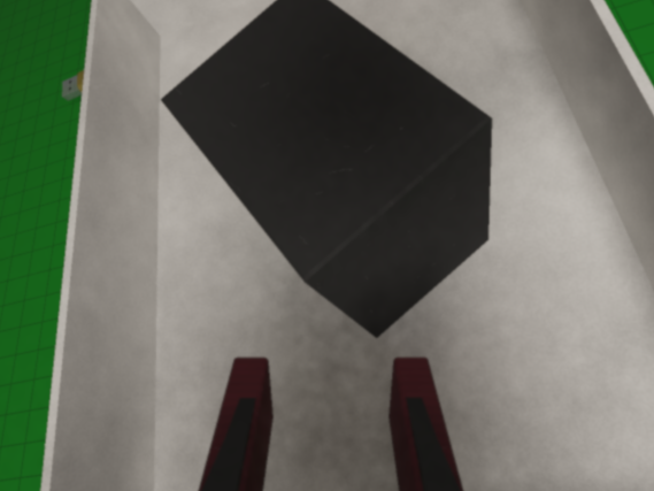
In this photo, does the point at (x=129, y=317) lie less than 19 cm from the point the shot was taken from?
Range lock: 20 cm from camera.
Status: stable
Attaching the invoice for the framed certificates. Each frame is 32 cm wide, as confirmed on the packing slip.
nope
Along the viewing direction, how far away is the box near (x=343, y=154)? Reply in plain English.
It's 12 cm away.
